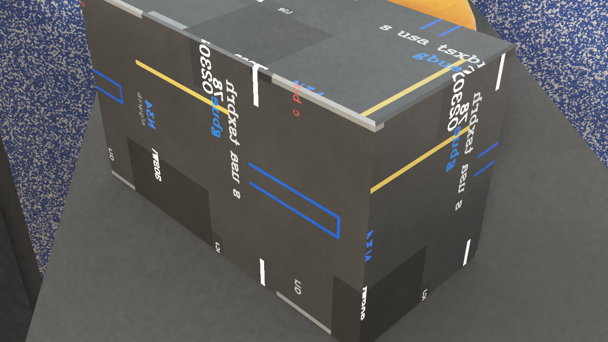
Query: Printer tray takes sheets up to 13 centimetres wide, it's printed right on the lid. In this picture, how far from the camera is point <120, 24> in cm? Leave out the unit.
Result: 22.6
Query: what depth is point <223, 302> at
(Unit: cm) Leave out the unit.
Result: 22.4
